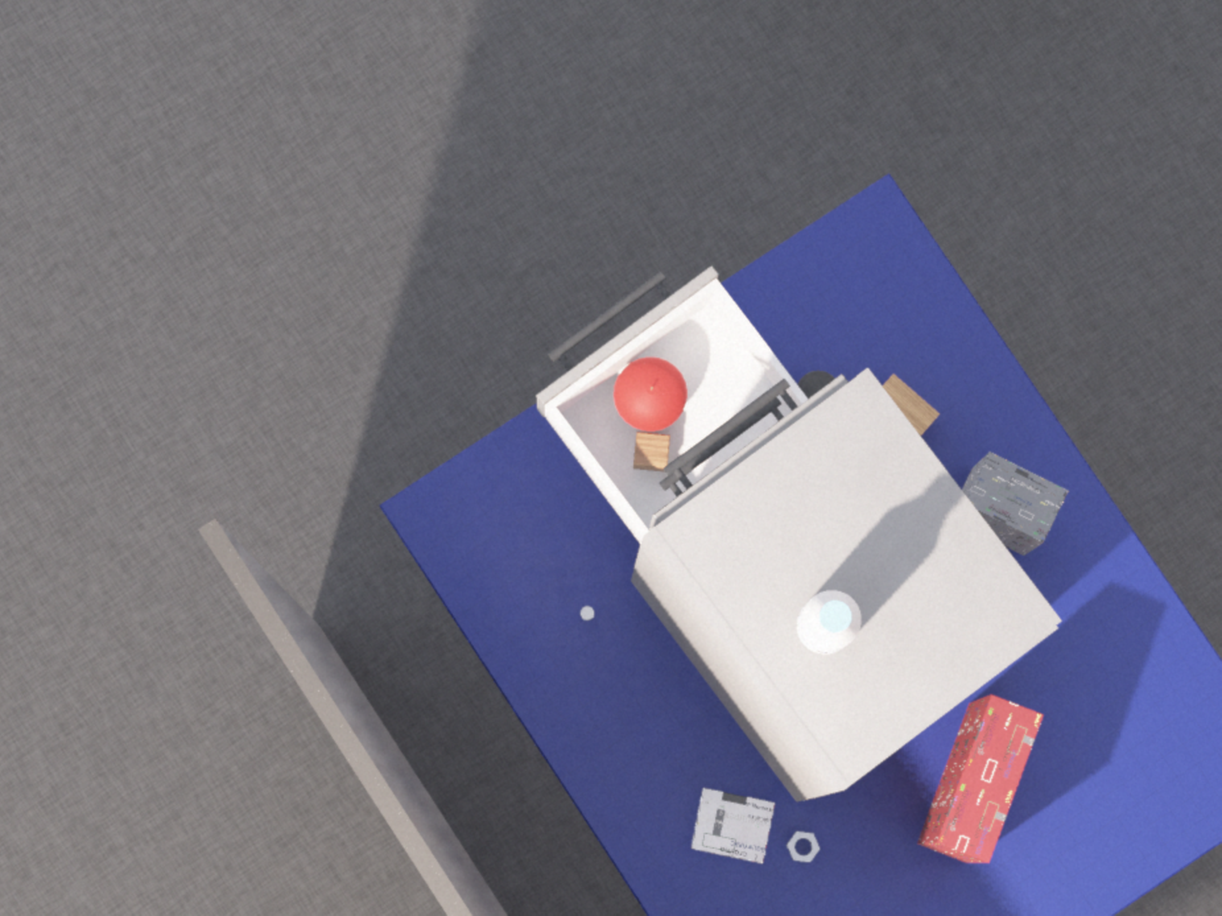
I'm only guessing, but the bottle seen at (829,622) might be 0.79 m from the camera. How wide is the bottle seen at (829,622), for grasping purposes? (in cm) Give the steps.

Distance ~ 324.6 cm
Edges: (806, 645), (852, 599)
Size in the image = sqrt((852 - 806)**2 + (645 - 599)**2) = 65 px
Focal length ~ 3400 px
True size = distance * size in the image / focal length = 324.6 * 65 / 3400 = 6.2 cm
